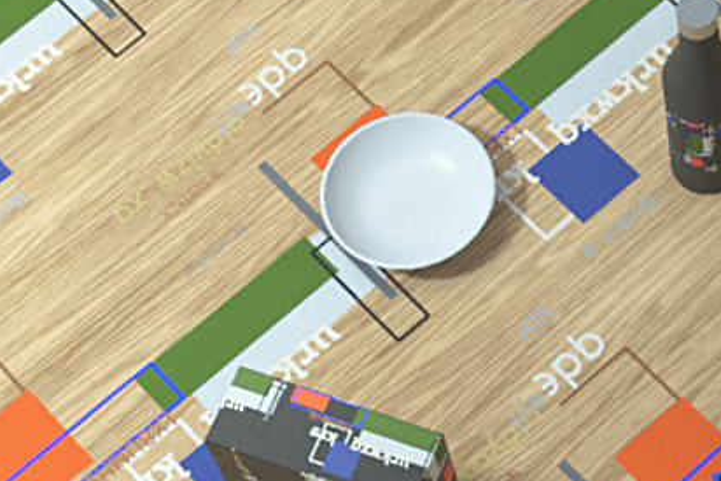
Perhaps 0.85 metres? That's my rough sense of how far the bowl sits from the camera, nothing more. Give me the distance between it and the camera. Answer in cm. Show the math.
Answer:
Real size ≈ 13.5 cm
Endpoints: (321, 191), (492, 191)
Size in the image = 492 - 321 = 171 px
Focal length ≈ 2810 px
Depth = focal length · real size / size in the image = 2810 · 13.5 / 171 = 221.8 cm
